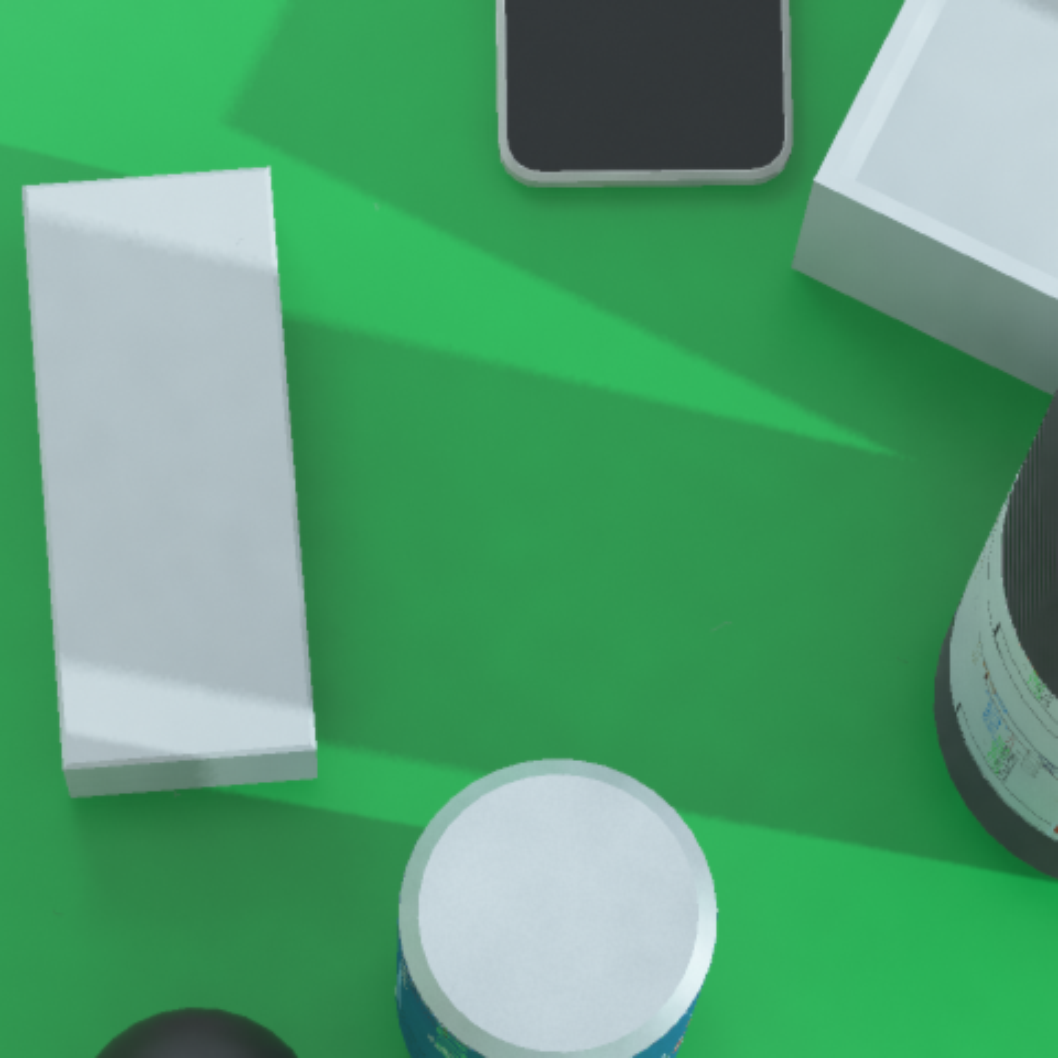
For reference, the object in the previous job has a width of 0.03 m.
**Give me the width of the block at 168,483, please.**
approximately 0.06 m

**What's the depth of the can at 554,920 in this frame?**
approximately 1.29 m

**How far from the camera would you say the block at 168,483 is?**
approximately 1.4 m

